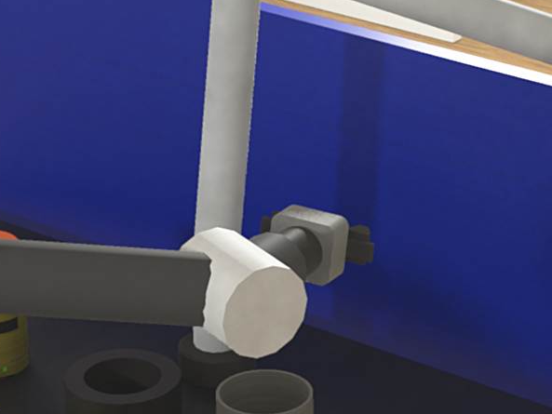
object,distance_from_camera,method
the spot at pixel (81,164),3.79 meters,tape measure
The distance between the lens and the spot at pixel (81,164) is 3.79 meters.
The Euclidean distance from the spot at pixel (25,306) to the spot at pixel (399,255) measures 0.95 meters.
